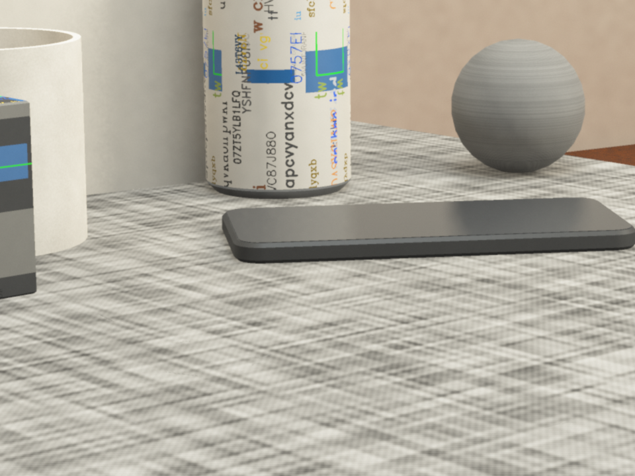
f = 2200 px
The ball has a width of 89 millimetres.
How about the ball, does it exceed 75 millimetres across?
Yes
